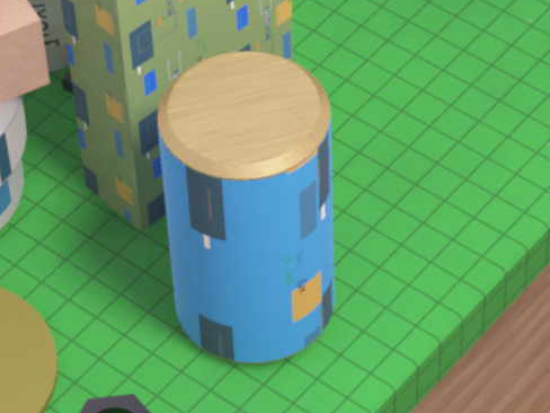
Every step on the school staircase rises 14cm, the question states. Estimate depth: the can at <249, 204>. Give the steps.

Physical span ≈ 6.5 cm
Opposite edges: (166, 209), (332, 205)
Apparent span = √((332 − 166)² + (209 − 205)²) = 166 px
Focal length ≈ 2520 px
Depth = focal length × physical span ÷ apparent span = 2520 × 6.5 ÷ 166 = 98.7 cm
